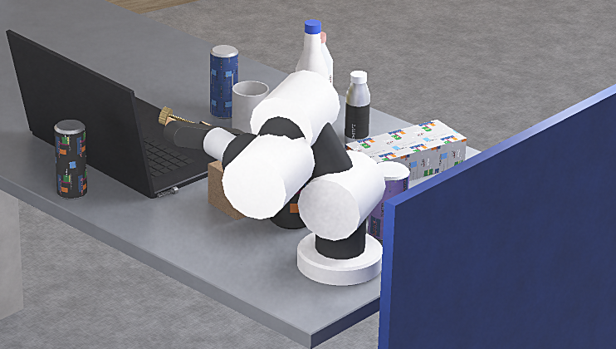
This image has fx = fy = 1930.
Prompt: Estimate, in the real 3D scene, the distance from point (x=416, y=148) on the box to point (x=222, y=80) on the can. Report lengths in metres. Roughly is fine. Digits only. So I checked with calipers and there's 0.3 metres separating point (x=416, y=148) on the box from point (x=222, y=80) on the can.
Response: 0.3

